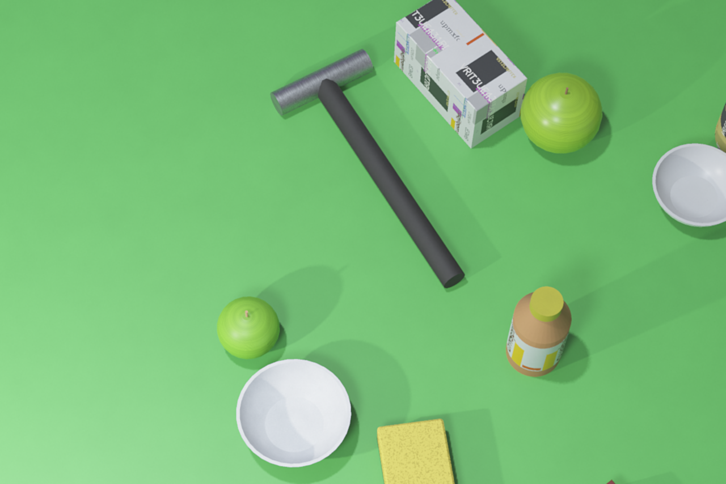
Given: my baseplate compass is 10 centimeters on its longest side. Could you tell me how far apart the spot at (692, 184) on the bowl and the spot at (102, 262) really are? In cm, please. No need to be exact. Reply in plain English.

A string stretched from the spot at (692, 184) on the bowl to the spot at (102, 262) would measure 61 centimeters.

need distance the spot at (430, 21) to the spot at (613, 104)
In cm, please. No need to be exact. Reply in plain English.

The distance from the spot at (430, 21) to the spot at (613, 104) is 22 centimeters.

